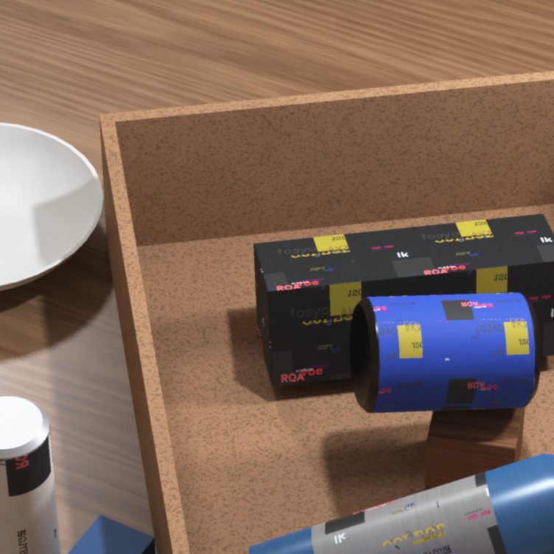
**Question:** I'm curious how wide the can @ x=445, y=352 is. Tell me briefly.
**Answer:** Probably around 0.07 metres.

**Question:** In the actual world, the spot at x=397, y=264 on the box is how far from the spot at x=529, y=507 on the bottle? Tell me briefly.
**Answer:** ~0.28 metres

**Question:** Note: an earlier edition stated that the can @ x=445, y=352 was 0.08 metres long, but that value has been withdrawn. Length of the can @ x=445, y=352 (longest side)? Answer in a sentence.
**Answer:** I'd put the can @ x=445, y=352 at 0.12 metres.

